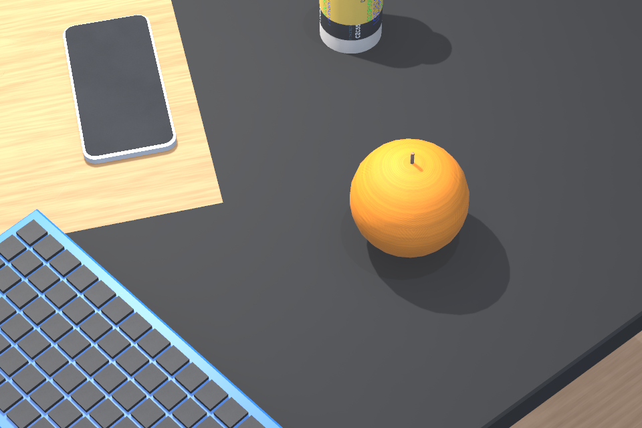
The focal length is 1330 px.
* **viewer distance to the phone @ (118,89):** 105.1 cm.
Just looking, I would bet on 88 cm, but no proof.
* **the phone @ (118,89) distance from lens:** 105.1 cm.
